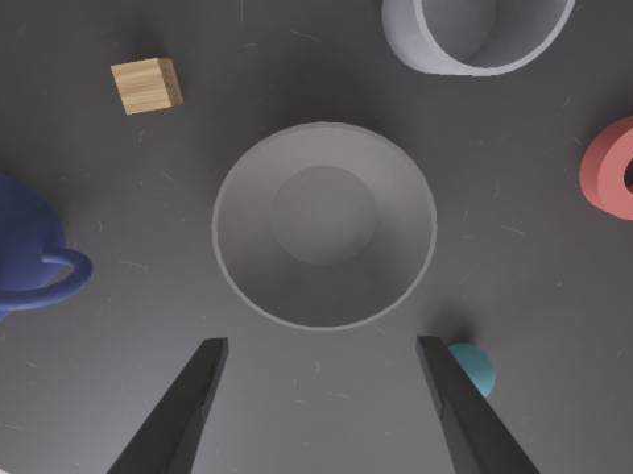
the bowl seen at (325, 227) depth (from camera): 0.281 m.
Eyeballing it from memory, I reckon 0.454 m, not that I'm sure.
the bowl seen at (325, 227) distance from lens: 0.281 m.
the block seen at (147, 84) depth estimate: 0.226 m.
